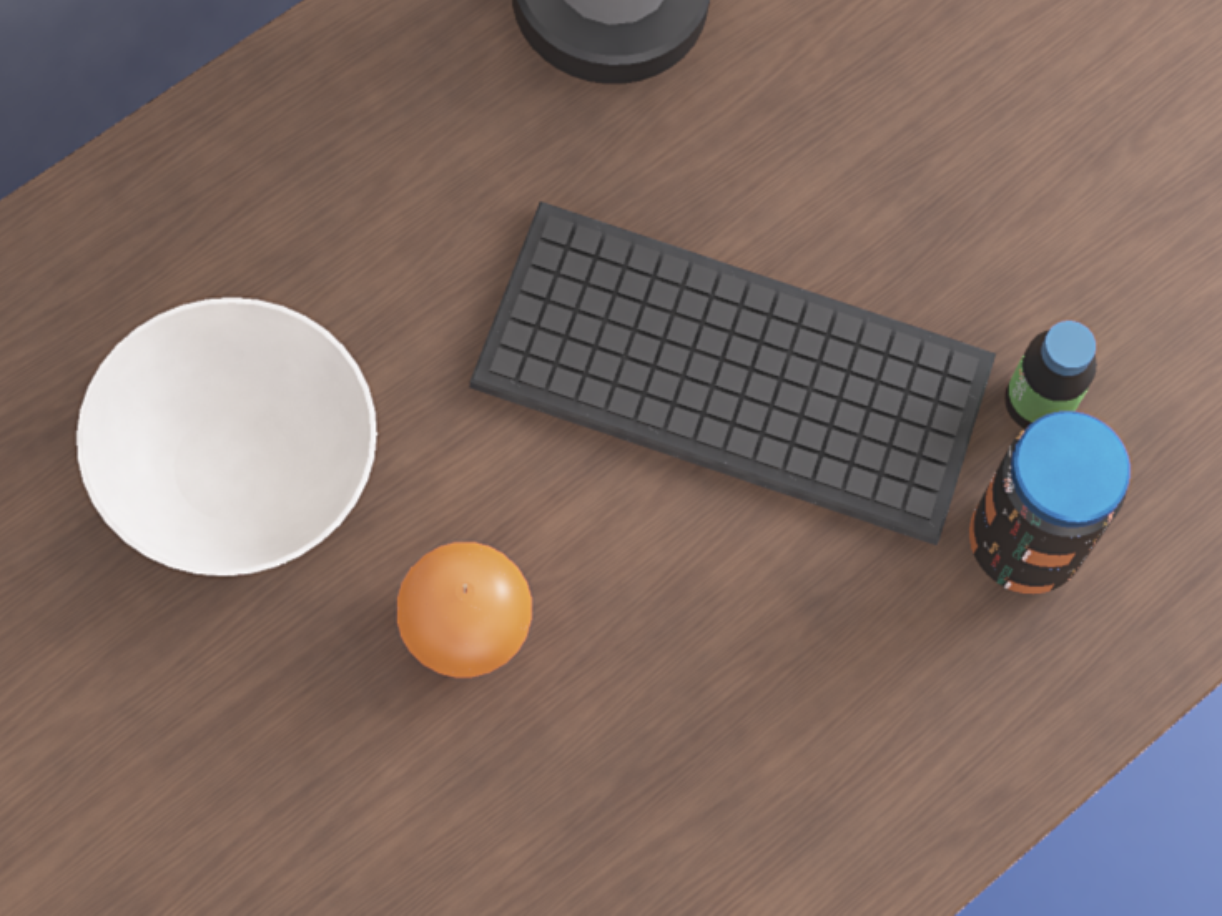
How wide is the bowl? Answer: Approximately 0.17 m
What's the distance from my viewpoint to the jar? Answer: Approximately 1.58 m
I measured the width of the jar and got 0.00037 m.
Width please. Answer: 0.00037 m can't be right. It looks like about 0.07 m.
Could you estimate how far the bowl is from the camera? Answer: Approximately 1.69 m
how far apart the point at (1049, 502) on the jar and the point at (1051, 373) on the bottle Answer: Approximately 0.12 m
